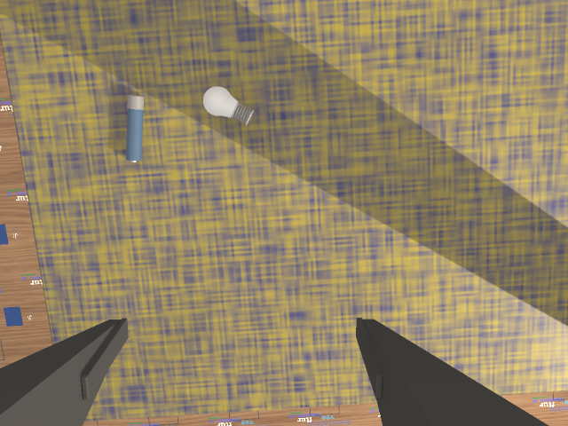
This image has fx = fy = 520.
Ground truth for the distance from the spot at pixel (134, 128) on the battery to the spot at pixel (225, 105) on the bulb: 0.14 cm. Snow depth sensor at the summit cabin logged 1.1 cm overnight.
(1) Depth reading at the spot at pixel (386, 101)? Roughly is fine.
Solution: I'd estimate 36 cm.
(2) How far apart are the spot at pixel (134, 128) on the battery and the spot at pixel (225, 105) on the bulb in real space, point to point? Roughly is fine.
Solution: I think there's been a mix-up: it looks like 7 cm, not 0.14 cm.
